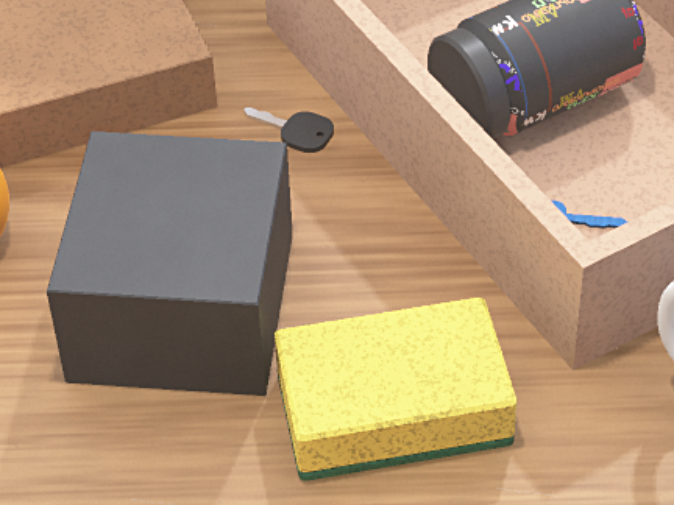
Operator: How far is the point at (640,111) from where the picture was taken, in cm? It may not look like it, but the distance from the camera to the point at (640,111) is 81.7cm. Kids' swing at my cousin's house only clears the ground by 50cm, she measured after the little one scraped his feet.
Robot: 81.7
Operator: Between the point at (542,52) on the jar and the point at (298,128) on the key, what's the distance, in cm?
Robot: 11.1
